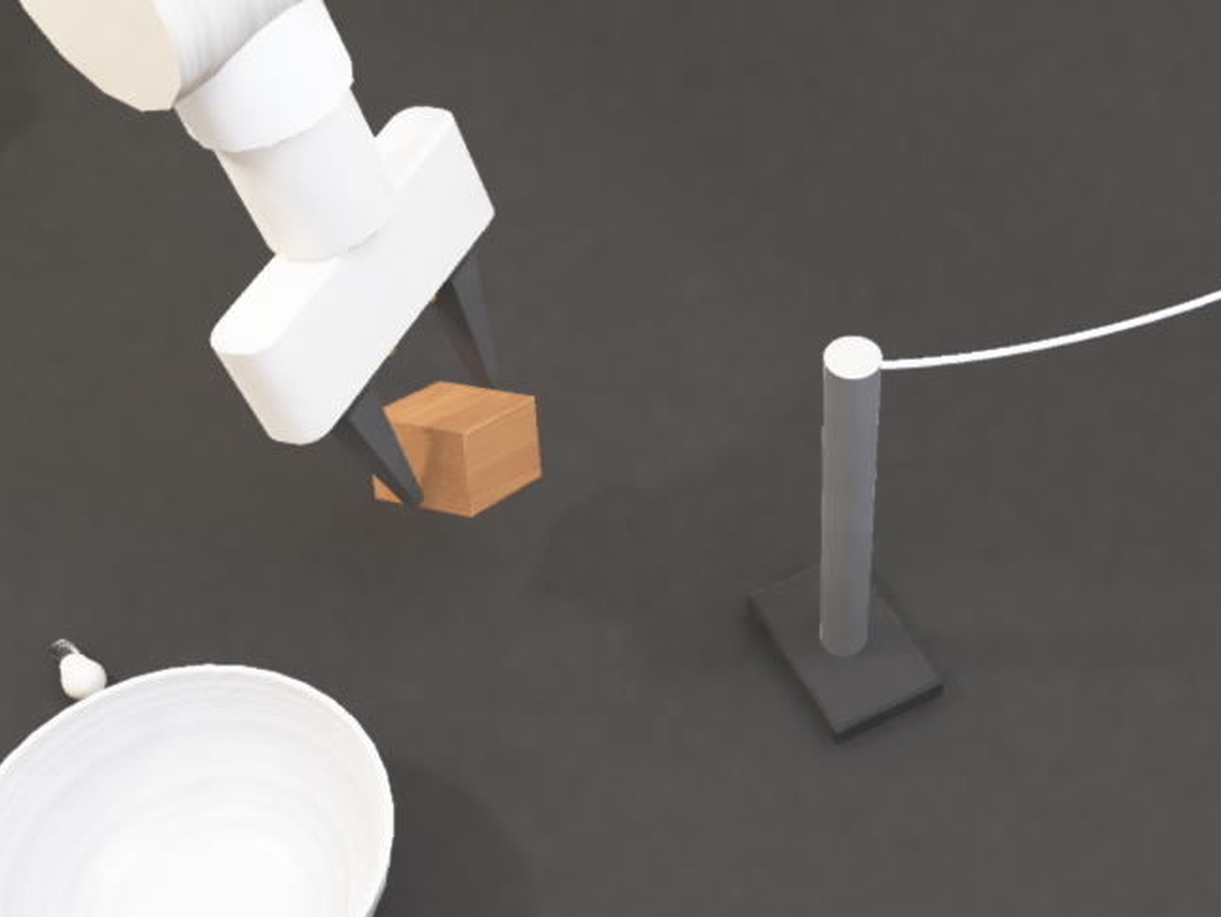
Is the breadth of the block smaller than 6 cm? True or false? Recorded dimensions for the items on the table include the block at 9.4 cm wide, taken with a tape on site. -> false
